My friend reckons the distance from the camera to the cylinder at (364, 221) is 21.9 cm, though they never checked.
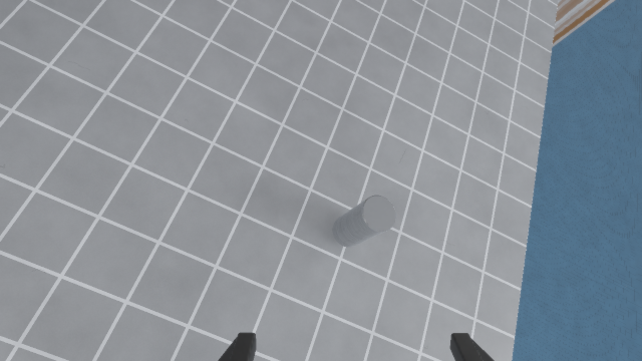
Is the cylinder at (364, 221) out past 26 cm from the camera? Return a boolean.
True
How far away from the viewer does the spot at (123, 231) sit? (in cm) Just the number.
33.1
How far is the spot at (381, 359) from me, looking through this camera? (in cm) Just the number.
36.5
